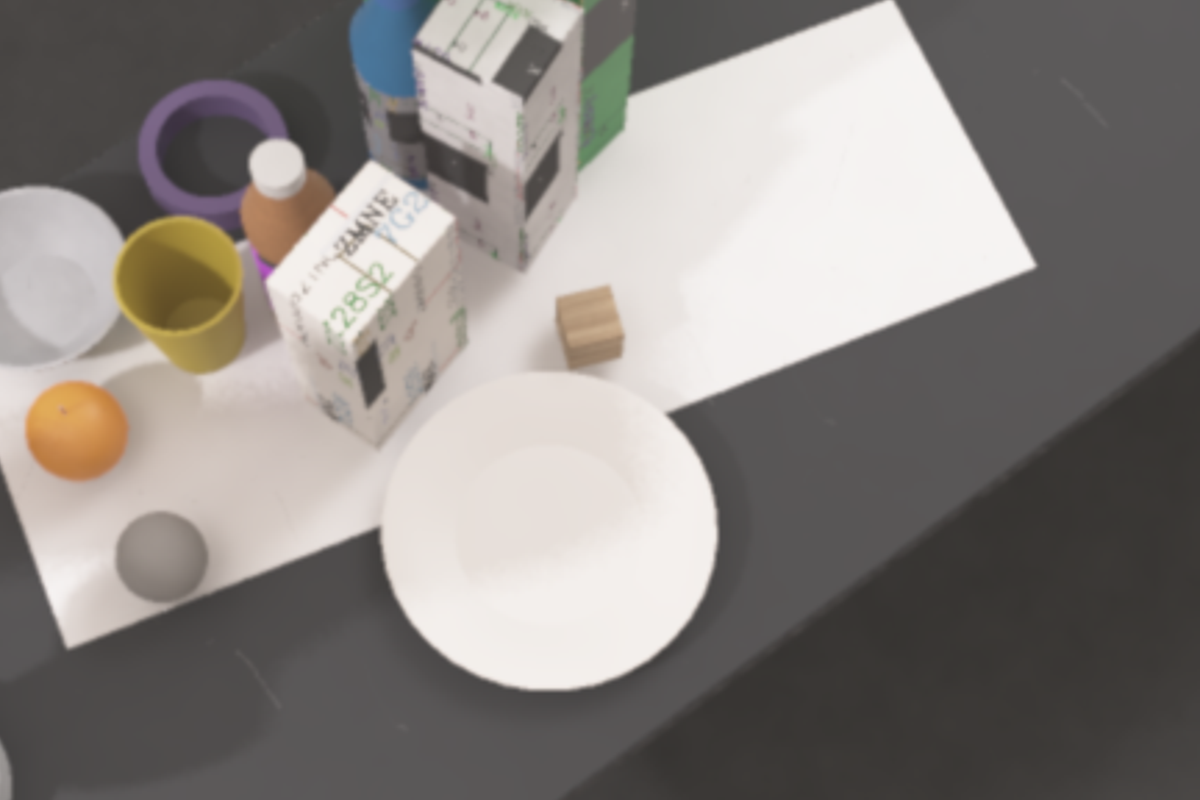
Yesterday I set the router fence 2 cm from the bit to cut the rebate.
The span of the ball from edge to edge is 5 cm.
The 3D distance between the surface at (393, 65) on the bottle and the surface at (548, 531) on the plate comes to 30 cm.
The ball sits 107 cm from the camera.
